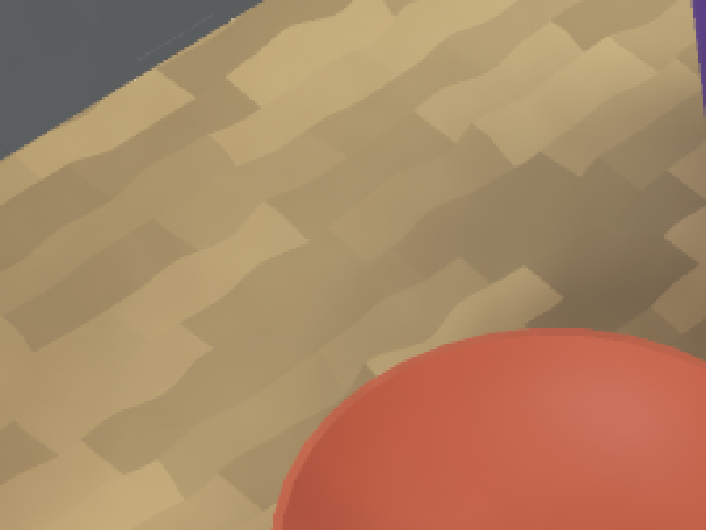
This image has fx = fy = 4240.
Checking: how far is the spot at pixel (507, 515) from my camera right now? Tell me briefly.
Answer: Estimated at 1.28 m.
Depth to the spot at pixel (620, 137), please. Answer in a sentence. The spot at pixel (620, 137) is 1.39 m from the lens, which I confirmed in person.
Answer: The depth is 1.39 m.
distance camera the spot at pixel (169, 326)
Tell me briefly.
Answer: 1.34 m from the camera.
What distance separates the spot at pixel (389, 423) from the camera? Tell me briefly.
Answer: Depth: 1.27 m.
